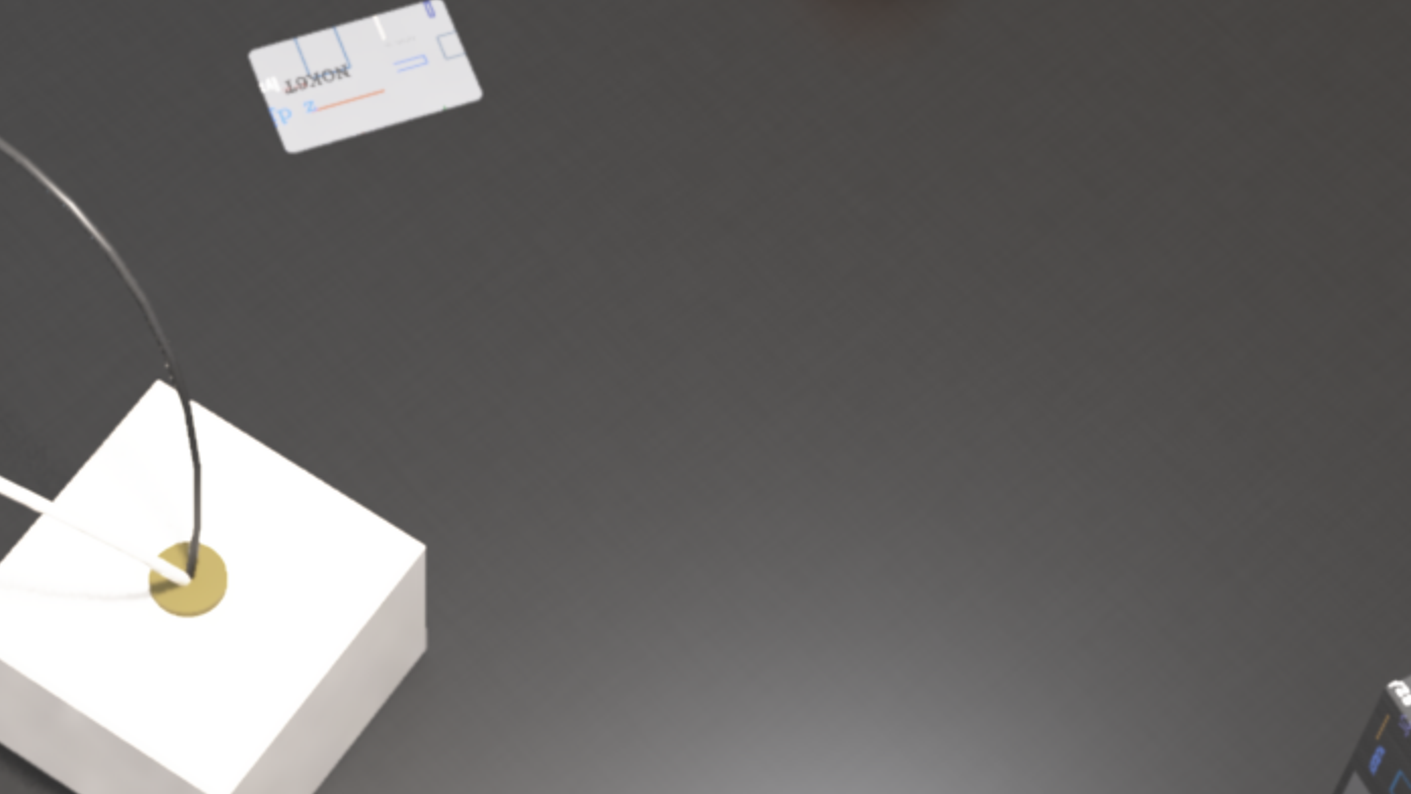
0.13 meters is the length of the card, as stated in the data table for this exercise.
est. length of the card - 0.13 meters
